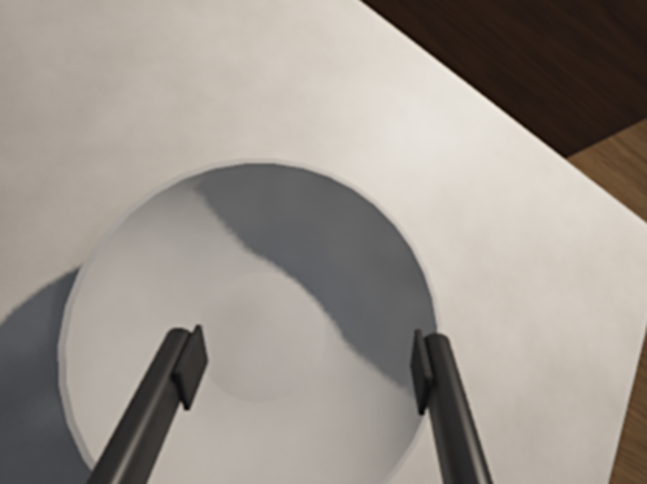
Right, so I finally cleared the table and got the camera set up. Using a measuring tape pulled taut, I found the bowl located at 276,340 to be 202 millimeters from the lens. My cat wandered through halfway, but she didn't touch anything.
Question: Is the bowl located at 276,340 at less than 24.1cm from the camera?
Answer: yes

